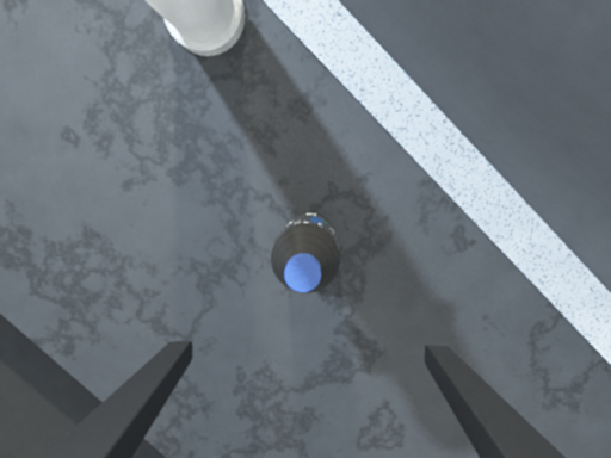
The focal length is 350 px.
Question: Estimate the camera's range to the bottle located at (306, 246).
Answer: Close to 308 mm.

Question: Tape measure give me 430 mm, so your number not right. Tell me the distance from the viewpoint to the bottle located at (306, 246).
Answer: That's 430 mm.

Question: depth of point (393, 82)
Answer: Depth: 1695 mm.

